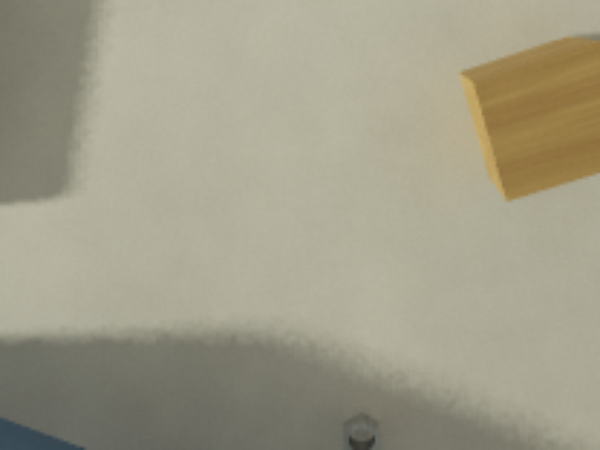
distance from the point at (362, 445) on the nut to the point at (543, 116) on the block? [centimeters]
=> 10 centimeters.
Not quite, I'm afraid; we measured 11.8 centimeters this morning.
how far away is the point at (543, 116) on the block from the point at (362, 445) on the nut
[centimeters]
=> 11.8 centimeters.
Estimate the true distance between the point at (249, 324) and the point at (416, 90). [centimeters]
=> 8.5 centimeters.
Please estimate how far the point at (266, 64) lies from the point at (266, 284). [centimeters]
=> 6.3 centimeters.
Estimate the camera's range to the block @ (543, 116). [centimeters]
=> 19.4 centimeters.
